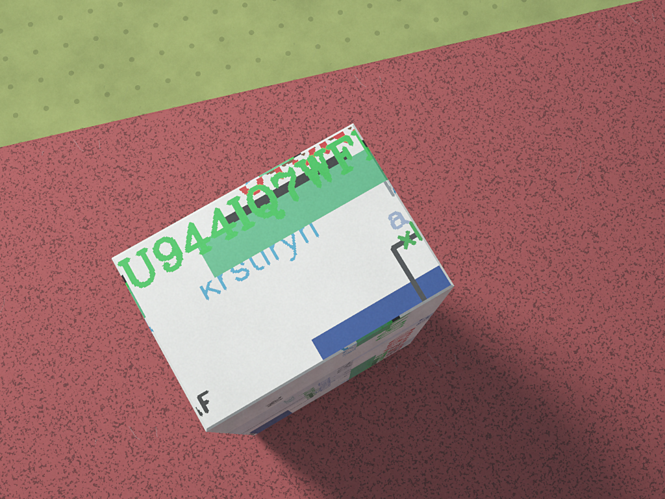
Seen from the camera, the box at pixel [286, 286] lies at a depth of 296 millimeters.
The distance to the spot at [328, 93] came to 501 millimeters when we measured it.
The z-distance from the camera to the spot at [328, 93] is 501 millimeters.
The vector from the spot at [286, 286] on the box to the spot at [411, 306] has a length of 41 millimeters.
